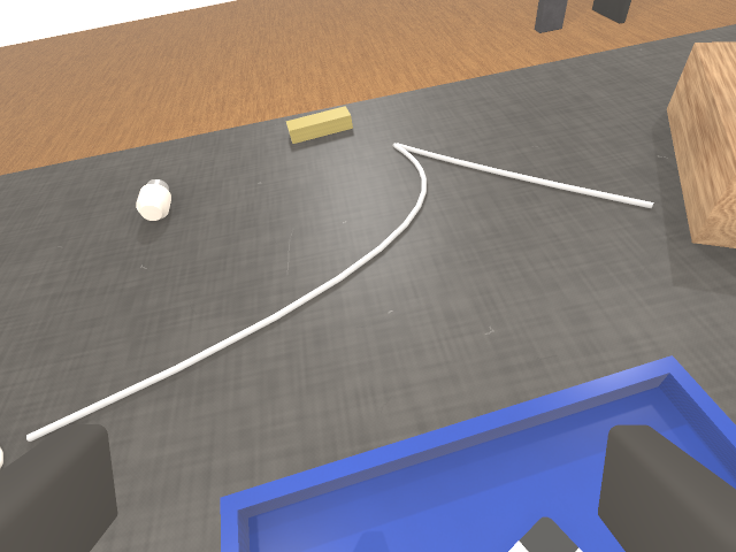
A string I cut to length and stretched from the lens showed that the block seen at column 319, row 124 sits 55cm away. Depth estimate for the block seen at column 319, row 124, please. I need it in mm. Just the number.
550
